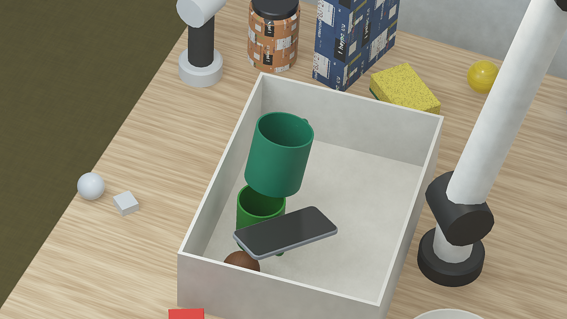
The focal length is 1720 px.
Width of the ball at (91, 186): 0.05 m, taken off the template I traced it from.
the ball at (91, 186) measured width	0.05 m
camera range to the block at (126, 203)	3.21 m
